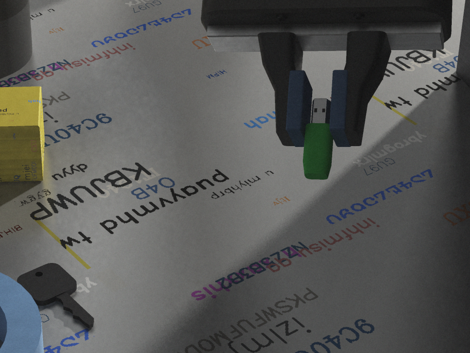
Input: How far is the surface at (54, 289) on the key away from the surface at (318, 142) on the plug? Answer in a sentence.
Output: I'd say 19.6 cm.
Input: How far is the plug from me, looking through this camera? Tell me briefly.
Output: Roughly 62.5 cm from the viewpoint.
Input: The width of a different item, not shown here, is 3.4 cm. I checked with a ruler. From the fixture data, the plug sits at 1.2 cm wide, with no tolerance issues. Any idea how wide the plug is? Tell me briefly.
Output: 1.2 cm
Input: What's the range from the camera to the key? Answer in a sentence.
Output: The camera is 73.5 cm from the key.
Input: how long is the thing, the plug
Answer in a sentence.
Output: It's 3.5 cm long.
